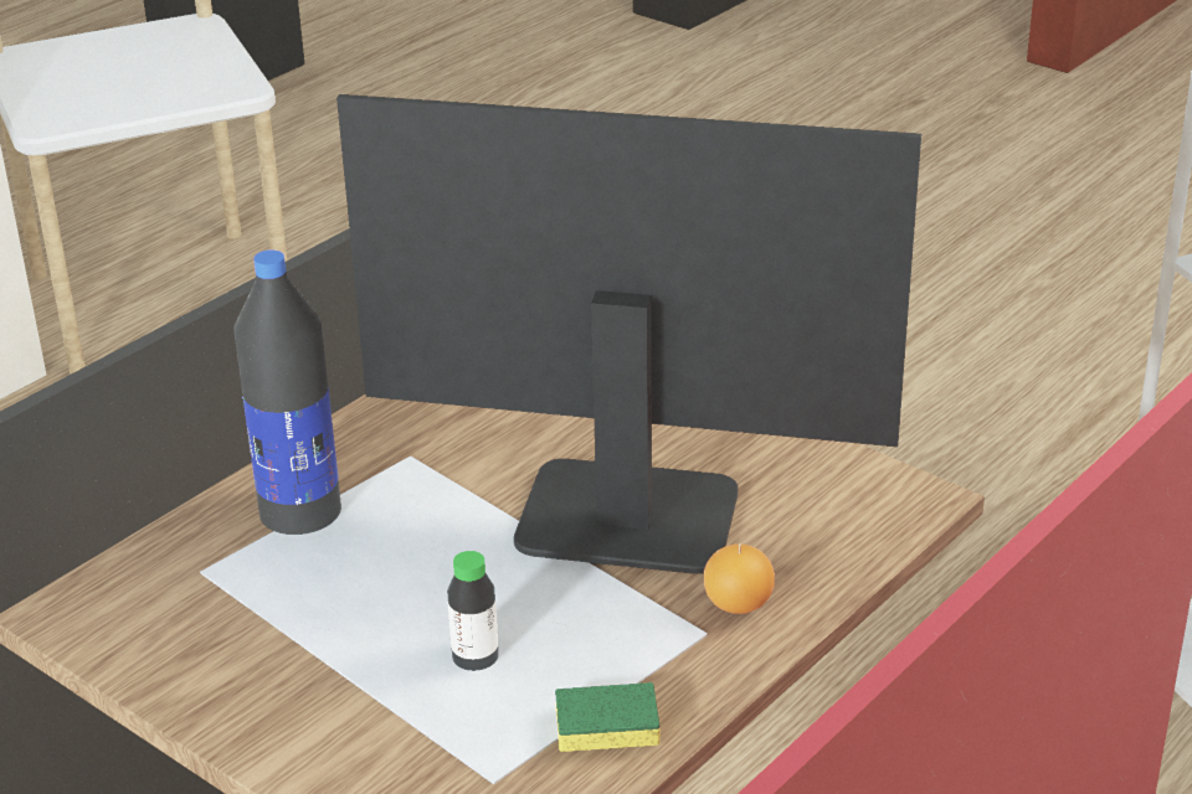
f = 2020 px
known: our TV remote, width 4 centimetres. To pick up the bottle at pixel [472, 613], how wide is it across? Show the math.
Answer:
Depth ≈ 191.7 cm
Endpoints: (448, 612), (495, 609)
Apparent size = sqrt((495 - 448)^2 + (612 - 609)^2) = 47 px
Physical size = depth * apparent size / focal length = 191.7 * 47 / 2020 = 4.5 cm
